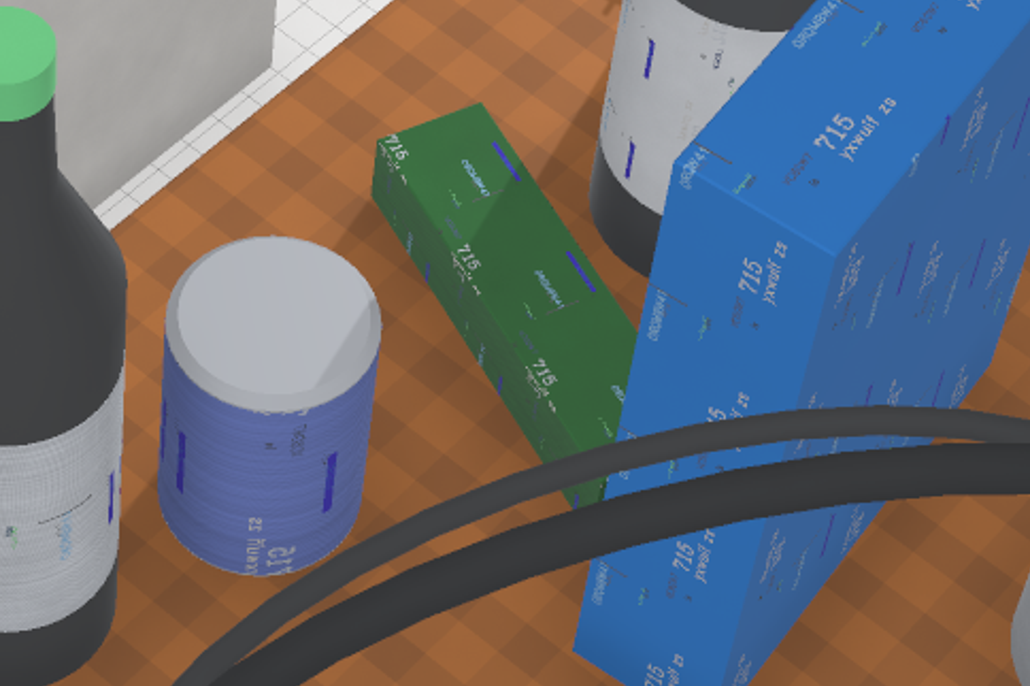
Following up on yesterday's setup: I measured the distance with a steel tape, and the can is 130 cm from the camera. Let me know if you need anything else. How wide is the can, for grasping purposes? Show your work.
Distance ≈ 130.0 cm (from the question)
Opposite edges: (163, 401), (371, 411)
Span in the image = √((371 − 163)² + (411 − 401)²) = 208 px
Focal length ≈ 3680 px
True span = distance × span in the image ÷ focal length = 130.0 × 208 ÷ 3680 = 7.3 cm
